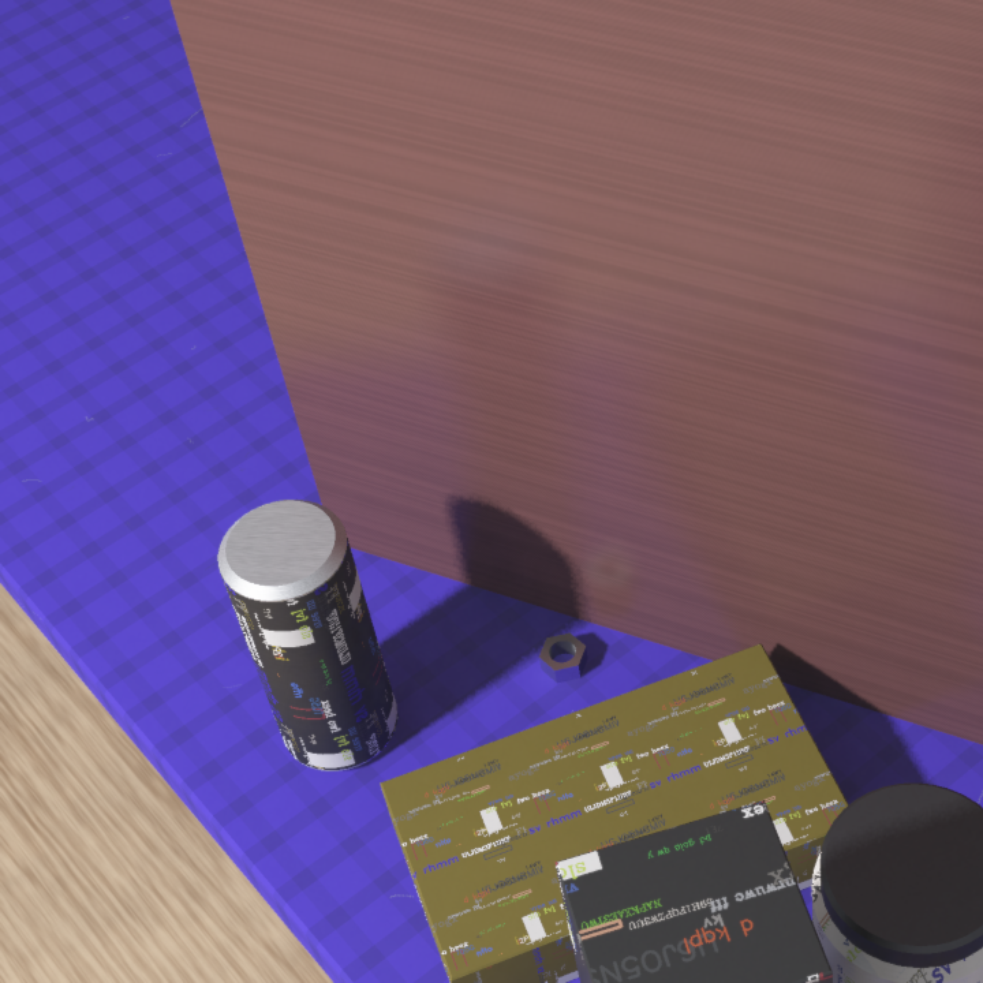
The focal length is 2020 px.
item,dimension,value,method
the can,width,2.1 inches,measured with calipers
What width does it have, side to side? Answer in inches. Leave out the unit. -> 2.1
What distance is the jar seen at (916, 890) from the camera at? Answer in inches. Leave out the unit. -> 30.5
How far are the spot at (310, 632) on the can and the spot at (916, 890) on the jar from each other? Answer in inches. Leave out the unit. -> 10.9
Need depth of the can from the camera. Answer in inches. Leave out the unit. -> 33.9
